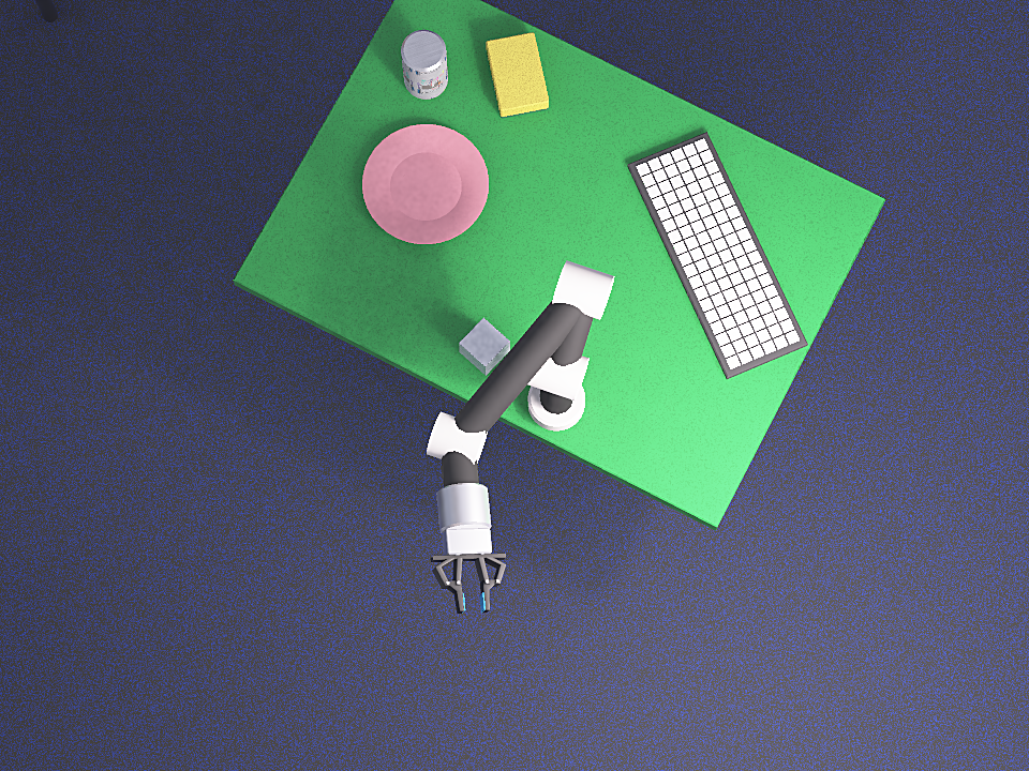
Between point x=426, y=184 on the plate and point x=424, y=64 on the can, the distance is 0.6 ft.
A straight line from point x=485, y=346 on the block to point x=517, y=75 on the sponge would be 1.4 ft long.
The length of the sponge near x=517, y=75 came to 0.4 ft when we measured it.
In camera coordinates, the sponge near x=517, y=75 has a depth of 12.8 ft.
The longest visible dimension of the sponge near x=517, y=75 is 0.4 ft.
